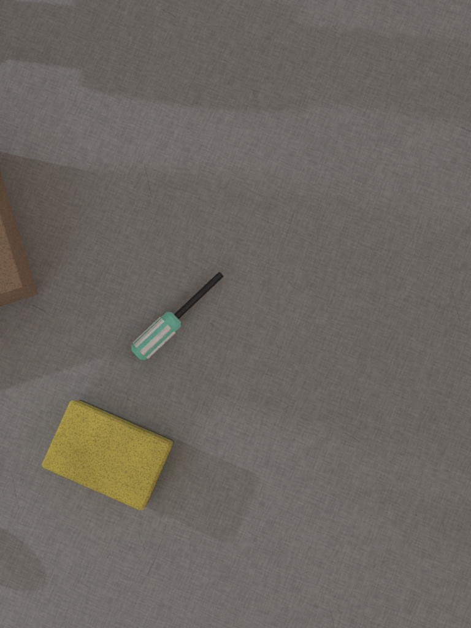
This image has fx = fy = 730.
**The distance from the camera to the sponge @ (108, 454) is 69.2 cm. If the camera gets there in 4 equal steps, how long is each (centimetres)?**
That would be 17.3 cm.

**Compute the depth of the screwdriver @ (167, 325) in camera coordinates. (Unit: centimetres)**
The depth is 71.9 cm.

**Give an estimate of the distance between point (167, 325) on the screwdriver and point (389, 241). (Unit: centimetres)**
Straight line: 24.3 cm.

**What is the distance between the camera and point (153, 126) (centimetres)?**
It's 76 cm away.

